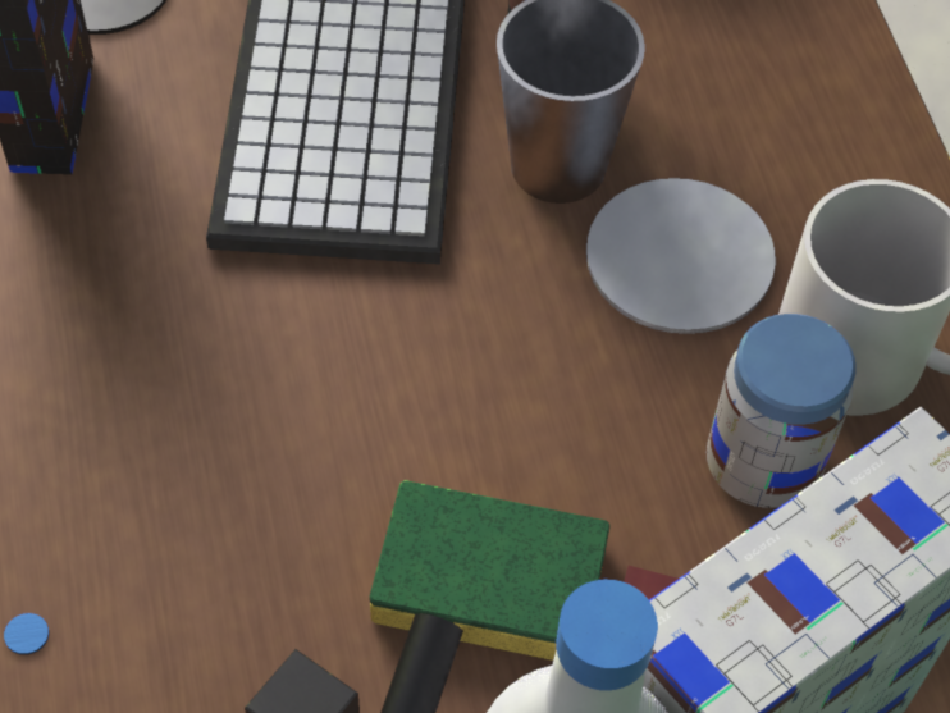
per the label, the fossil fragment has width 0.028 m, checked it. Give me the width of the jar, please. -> roughly 0.059 m
